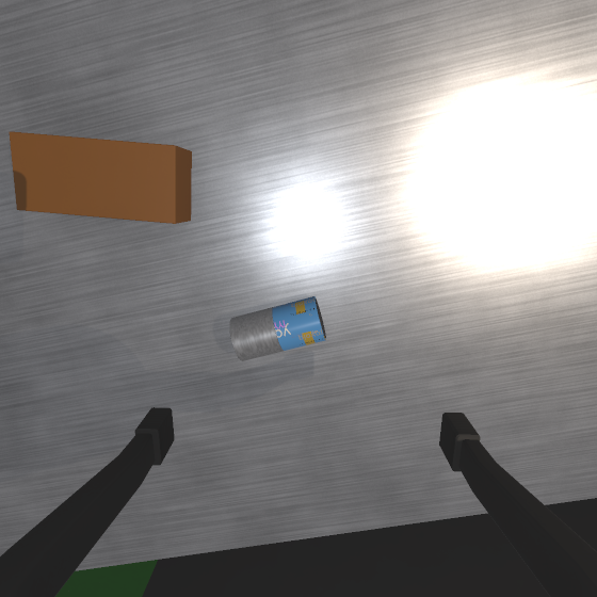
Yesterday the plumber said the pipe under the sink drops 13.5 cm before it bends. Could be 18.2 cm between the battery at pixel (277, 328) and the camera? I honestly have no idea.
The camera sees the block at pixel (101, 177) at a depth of 19.2 cm.
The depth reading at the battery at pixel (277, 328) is 21 cm.
